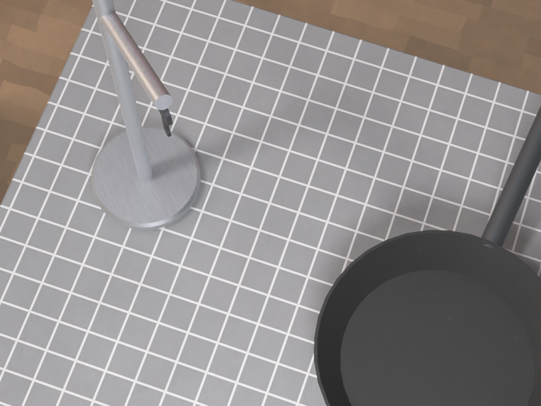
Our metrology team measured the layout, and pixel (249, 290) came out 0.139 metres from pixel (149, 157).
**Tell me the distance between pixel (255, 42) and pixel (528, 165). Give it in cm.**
Straight-line distance, pixel (255, 42) to pixel (528, 165): 26 centimeters.

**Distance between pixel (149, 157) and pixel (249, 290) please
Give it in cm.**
A straight line from pixel (149, 157) to pixel (249, 290) would be 13.9 centimeters long.

